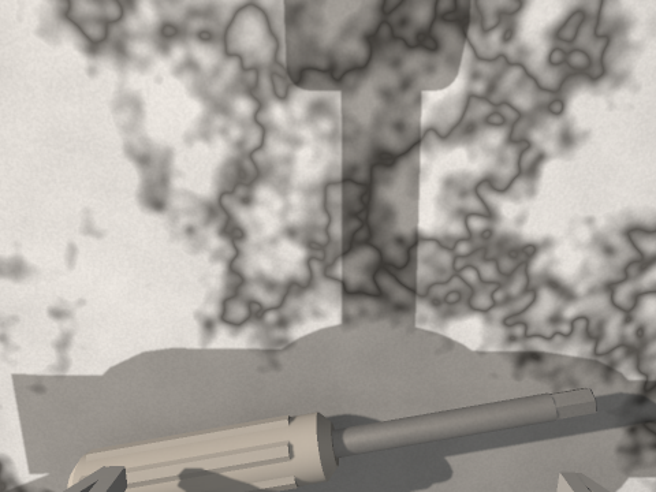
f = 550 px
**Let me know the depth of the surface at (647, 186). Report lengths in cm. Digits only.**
12.7

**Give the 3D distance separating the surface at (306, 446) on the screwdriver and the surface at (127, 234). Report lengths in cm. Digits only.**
6.6

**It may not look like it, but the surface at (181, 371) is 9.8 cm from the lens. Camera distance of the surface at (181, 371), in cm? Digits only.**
9.8

